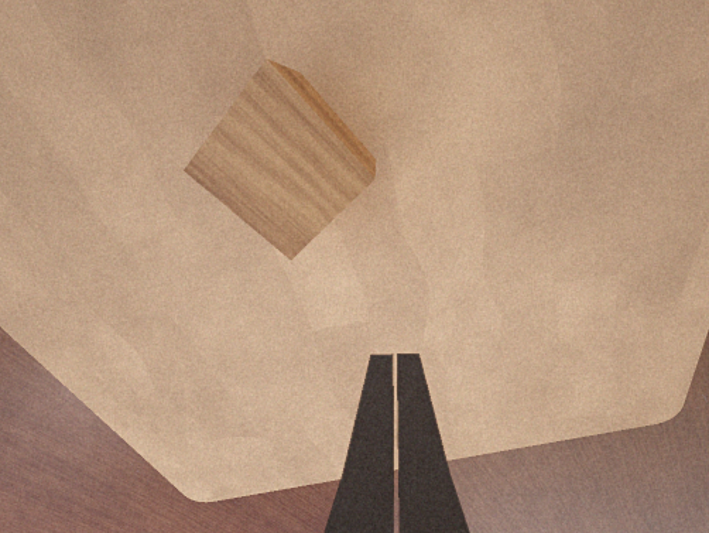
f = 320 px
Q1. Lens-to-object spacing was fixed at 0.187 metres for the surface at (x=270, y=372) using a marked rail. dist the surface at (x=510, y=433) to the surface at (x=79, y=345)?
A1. It comes to 0.264 metres.

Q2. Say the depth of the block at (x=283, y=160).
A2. 0.097 metres.

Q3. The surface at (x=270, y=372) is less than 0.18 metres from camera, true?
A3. no

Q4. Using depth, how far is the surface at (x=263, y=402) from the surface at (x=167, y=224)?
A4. It comes to 0.115 metres.

